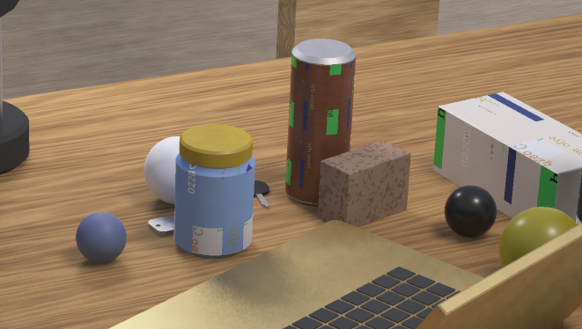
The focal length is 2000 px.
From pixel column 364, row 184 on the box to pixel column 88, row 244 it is 0.8 ft.
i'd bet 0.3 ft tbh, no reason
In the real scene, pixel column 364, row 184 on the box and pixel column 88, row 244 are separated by 0.8 ft, point to point.
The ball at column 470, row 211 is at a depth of 5.3 ft.
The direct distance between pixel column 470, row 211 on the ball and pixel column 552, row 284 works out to 1 ft.
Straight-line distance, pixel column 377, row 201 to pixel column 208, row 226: 0.5 ft.
